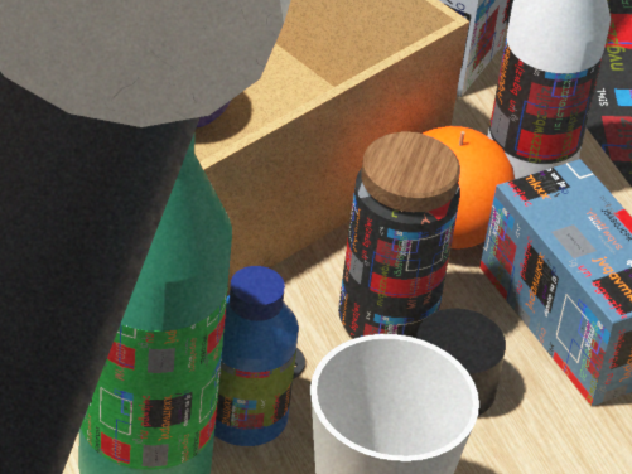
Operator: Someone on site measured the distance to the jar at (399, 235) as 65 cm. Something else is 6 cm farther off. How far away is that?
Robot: 71 cm
